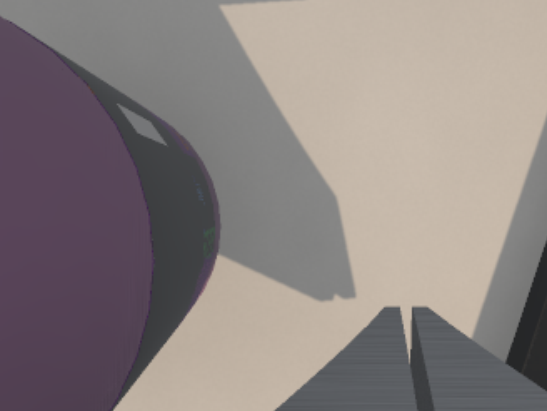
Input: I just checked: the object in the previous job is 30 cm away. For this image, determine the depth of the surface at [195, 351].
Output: 16.9 cm
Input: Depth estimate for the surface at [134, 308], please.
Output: 7.2 cm
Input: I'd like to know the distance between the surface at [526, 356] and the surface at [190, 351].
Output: 6.6 cm
